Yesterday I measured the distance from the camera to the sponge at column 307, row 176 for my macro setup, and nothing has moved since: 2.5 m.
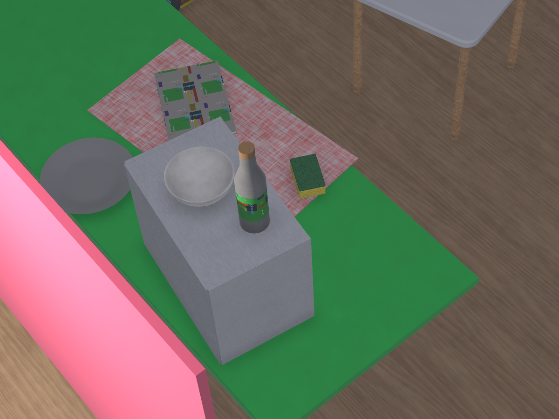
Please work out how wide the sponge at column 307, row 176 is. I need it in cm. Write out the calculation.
Depth = 250.0 cm (your figure)
Edges: (293, 180), (321, 172)
Size in pixels = sqrt((321 - 293)**2 + (180 - 172)**2) = 29 px
Focal length ~ 1140 px
True size = depth * size in pixels / focal length = 250.0 * 29 / 1140 = 6.4 cm
